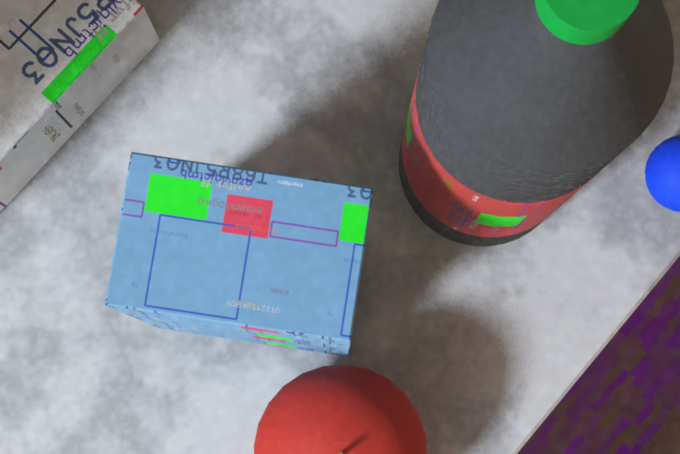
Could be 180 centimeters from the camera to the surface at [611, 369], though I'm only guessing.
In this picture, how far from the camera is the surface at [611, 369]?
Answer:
154.5 centimeters.
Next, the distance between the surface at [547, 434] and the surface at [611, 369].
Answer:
10.4 centimeters.
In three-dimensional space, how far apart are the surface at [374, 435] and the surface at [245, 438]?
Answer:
9.9 centimeters.
